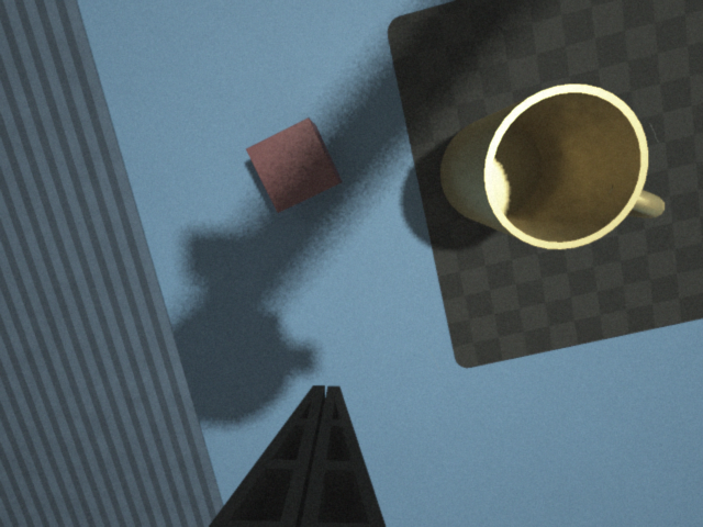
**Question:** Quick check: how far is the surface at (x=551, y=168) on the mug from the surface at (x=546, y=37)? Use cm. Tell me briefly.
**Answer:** 8.4 cm

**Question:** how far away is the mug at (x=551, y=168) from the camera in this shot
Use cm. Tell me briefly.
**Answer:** That's 26.7 cm.

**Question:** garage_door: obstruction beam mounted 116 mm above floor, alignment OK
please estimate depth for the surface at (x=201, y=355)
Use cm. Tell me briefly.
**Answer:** Maybe 32.1 cm.

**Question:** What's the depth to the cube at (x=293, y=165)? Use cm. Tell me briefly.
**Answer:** About 24.9 cm from the camera.

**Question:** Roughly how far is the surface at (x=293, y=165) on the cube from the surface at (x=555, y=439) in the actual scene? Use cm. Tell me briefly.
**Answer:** About 28.8 cm, straight-line.

